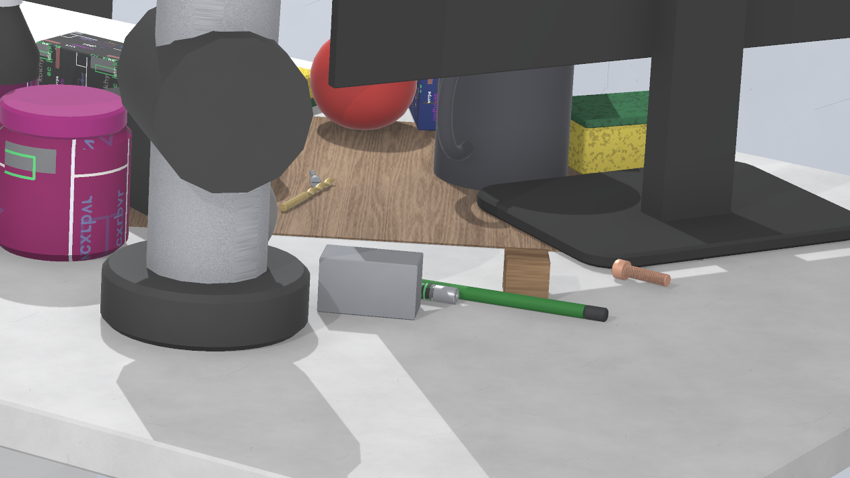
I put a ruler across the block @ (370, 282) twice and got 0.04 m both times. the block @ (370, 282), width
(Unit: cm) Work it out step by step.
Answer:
Actual span ≈ 4.0 cm (your figure)
No estimate is needed, so the answer is 4.0 cm.
